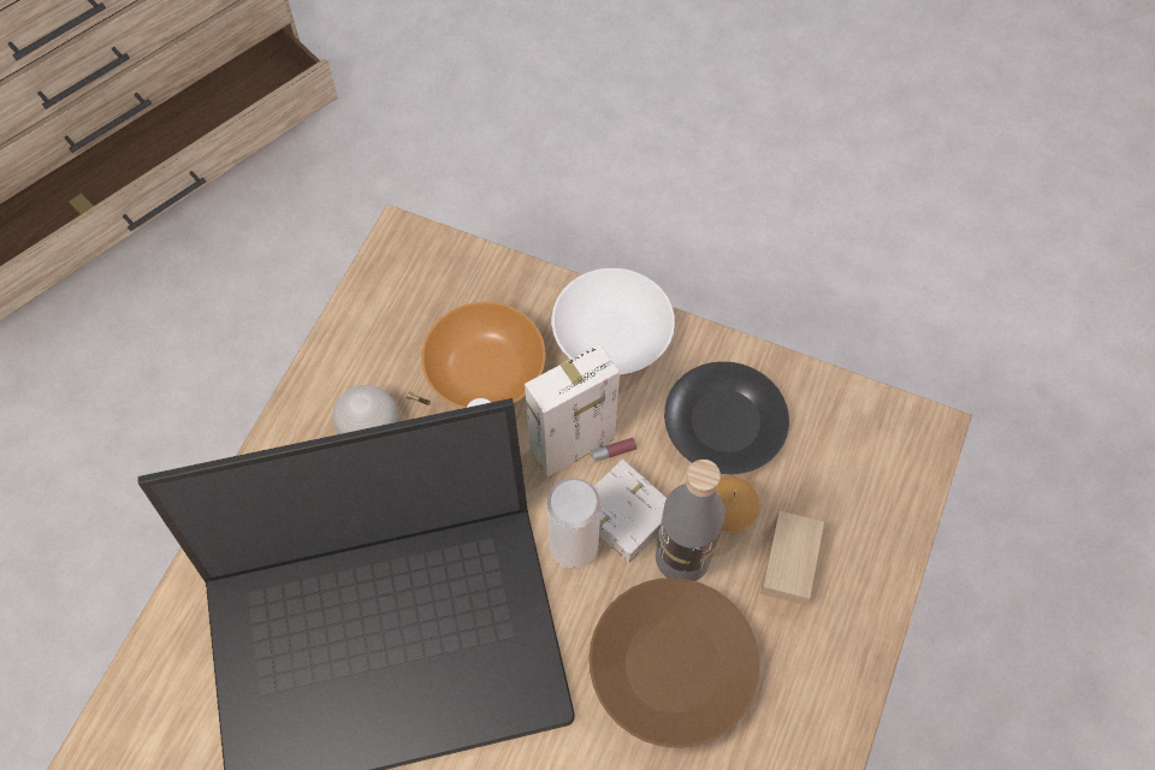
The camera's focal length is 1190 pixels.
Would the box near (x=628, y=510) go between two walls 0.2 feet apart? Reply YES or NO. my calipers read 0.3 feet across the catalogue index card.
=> NO.
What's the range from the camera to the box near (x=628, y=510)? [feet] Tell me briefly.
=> Roughly 4.2 feet.
